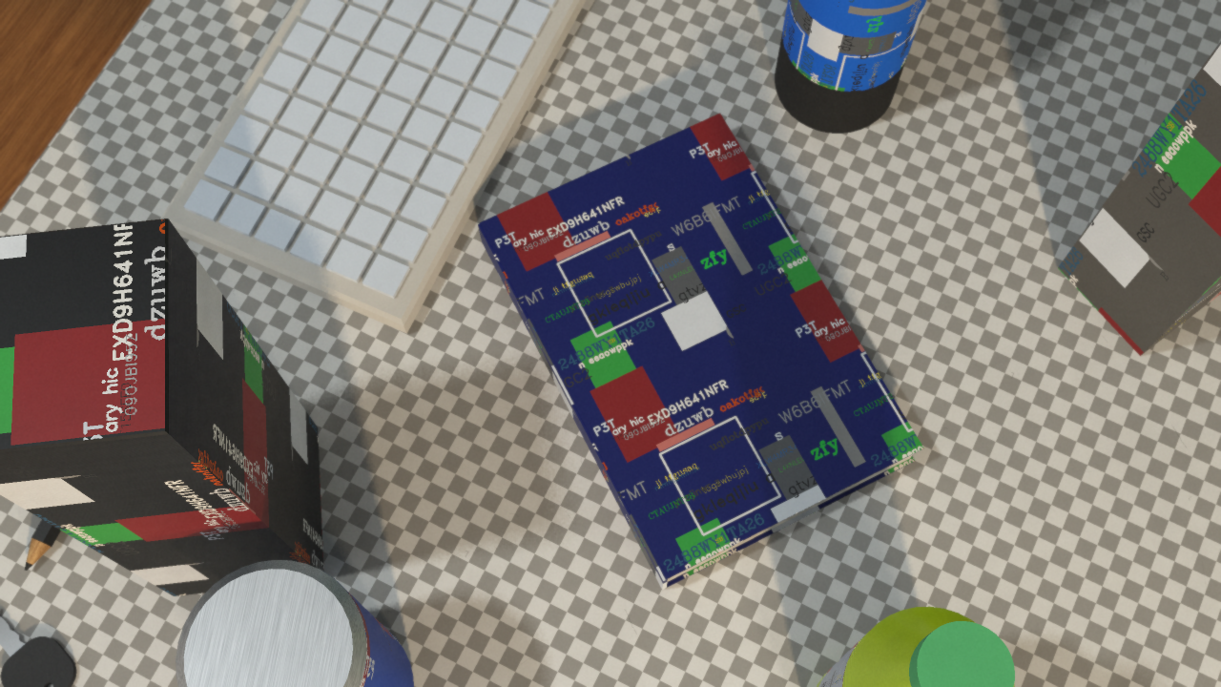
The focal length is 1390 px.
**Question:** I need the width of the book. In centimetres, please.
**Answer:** 12.9 cm

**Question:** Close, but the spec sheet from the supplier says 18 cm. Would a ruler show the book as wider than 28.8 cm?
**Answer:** no

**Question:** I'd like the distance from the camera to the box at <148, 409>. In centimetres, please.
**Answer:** 56.7 cm

